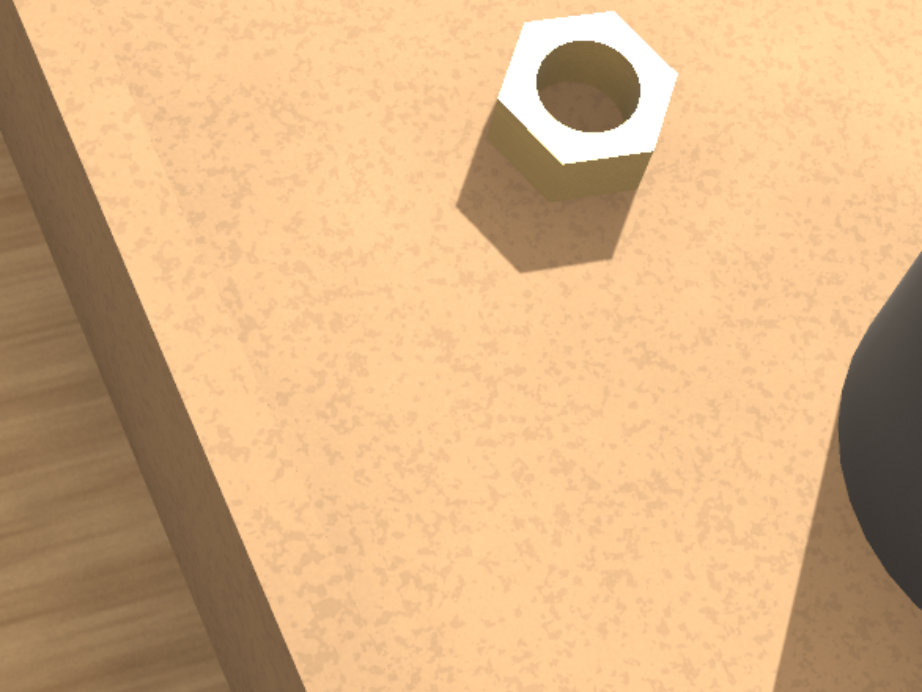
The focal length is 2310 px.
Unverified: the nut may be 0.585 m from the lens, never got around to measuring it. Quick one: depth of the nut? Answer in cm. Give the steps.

Real size: about 3.2 cm
Edge pixels: (503, 81), (658, 132)
Size in pixels = sqrt((658 - 503)^2 + (132 - 81)^2) = 163 px
Distance = focal length * real size / size in pixels = 2310 * 3.2 / 163 = 45.3 cm
